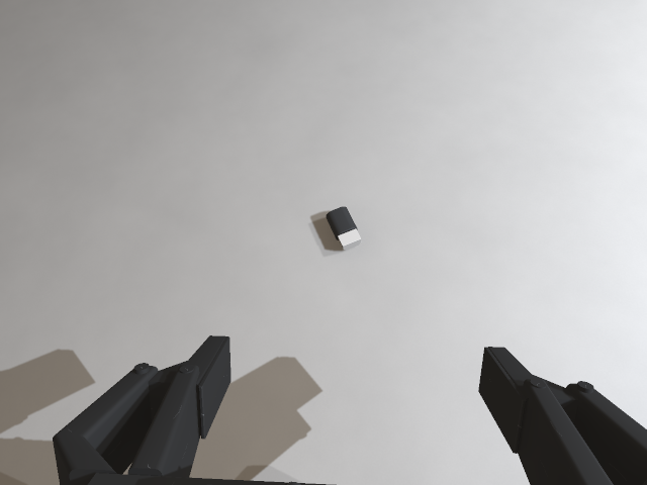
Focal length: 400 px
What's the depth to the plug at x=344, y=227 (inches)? About 10.2in.
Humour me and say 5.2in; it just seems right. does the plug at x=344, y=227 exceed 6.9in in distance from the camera yes
